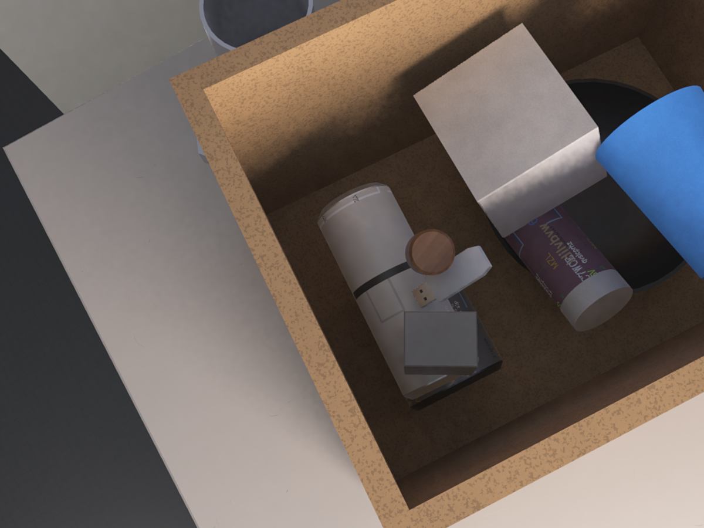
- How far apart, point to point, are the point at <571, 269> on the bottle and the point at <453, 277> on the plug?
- Roughly 85 mm in a straight line.
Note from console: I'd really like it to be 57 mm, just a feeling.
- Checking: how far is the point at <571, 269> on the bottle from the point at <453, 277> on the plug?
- Close to 85 mm.
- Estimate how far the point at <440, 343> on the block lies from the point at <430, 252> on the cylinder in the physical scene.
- The distance is about 51 mm.
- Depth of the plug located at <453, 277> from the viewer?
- I'd estimate 415 mm.
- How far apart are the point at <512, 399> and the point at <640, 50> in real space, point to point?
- It's about 317 mm.
